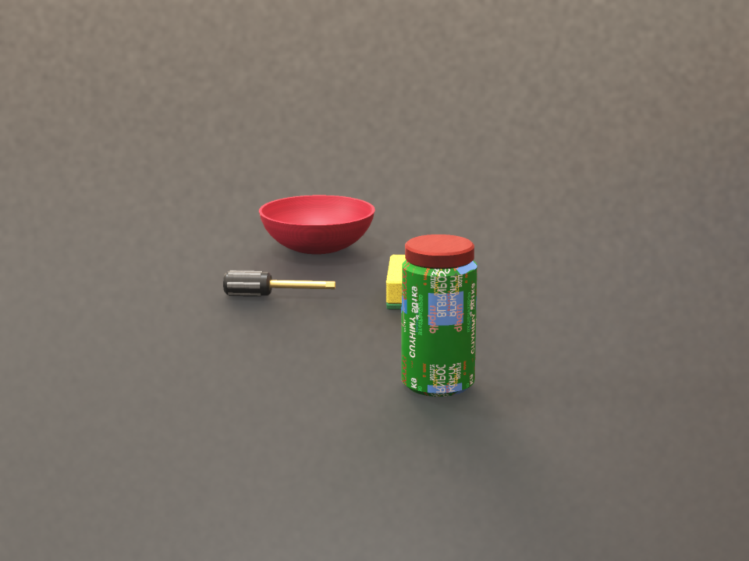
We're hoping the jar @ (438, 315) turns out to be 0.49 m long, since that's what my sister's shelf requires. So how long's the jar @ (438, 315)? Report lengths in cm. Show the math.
Distance from the camera ≈ 132.9 cm
Edge pixels: (438, 396), (439, 234)
Size in the image = sqrt((439 - 438)^2 + (396 - 234)^2) = 162 px
Focal length ≈ 1480 px
True size = distance from the camera * size in the image / focal length = 132.9 * 162 / 1480 = 14.5 cm
